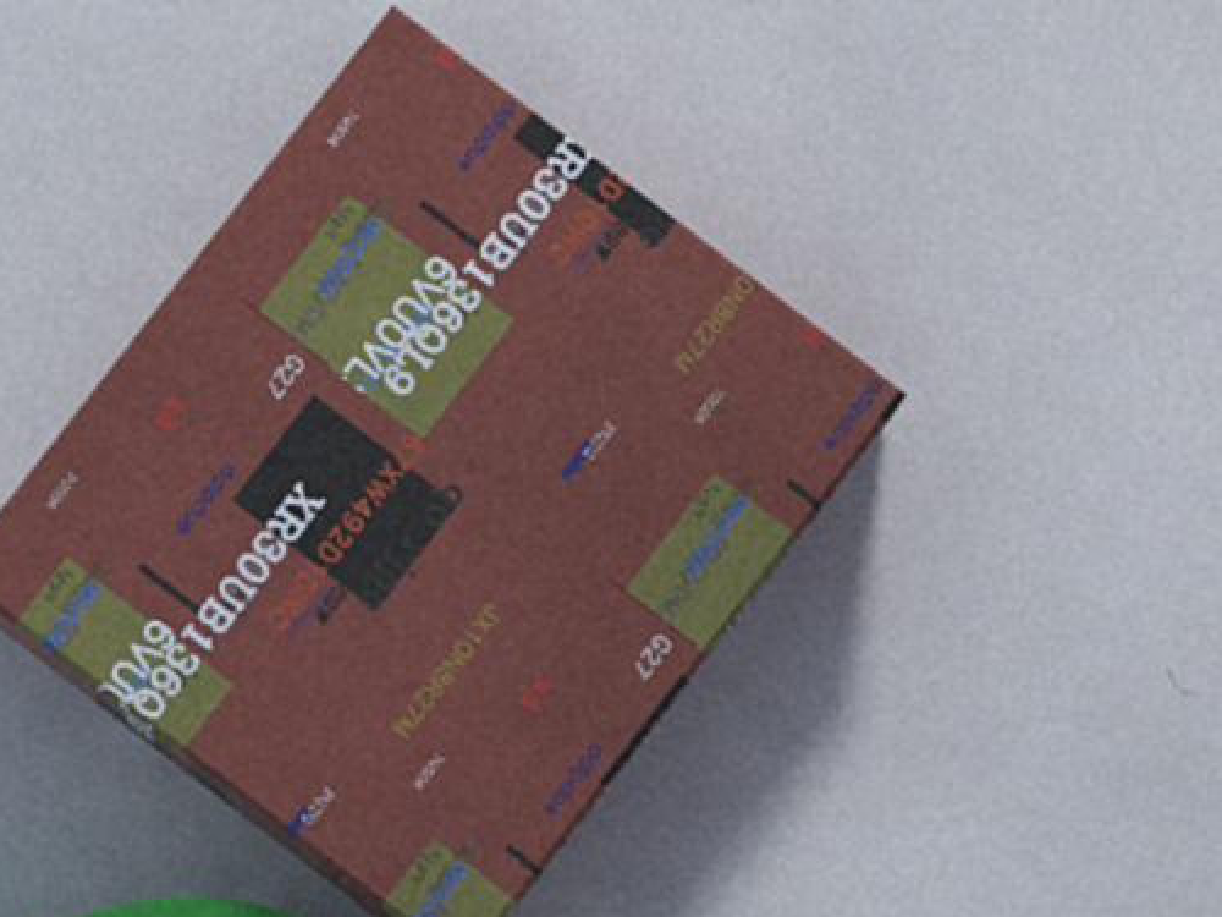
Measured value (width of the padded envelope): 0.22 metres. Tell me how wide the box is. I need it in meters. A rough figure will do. 0.07
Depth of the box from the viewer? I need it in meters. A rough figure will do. 0.74
